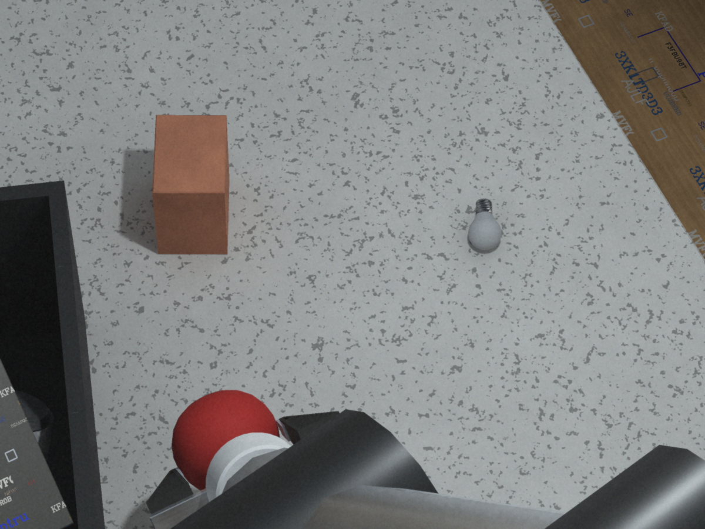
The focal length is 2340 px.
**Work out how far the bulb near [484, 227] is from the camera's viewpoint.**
5.4 ft.

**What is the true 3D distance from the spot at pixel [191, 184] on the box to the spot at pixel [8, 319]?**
0.5 ft.

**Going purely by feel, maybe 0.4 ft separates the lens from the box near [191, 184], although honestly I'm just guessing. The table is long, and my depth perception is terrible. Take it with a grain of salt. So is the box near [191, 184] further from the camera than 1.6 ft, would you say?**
Yep.

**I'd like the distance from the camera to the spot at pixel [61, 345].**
5.3 ft.

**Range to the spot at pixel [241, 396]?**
4.8 ft.

